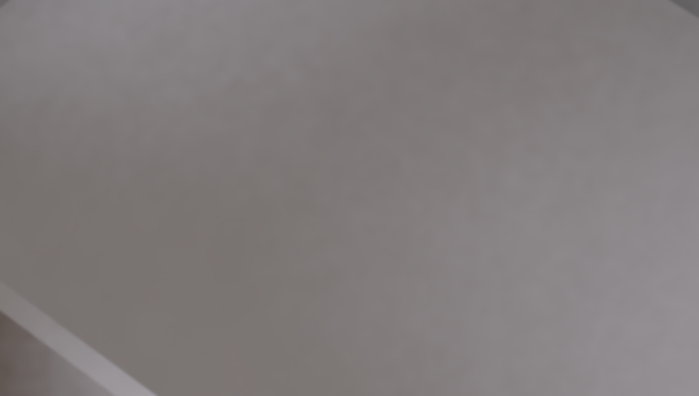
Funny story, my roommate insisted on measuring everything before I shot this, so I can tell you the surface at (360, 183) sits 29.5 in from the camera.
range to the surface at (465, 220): 29.2 in.
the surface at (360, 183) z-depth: 29.5 in.
